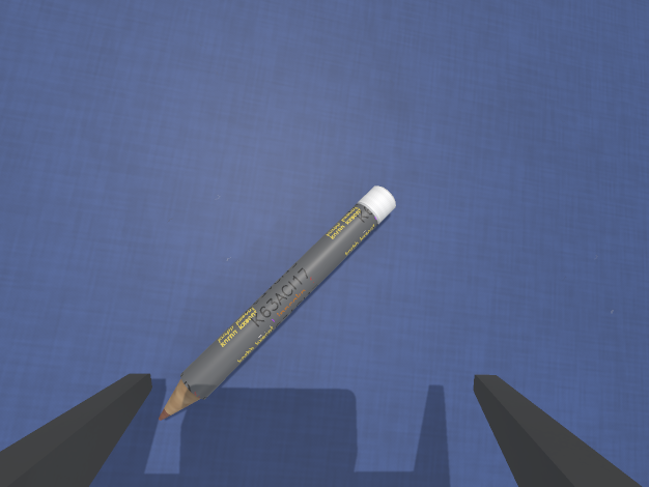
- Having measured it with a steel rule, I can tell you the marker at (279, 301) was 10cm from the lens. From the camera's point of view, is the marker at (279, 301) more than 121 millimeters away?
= Nope
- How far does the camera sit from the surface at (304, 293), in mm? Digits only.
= 103
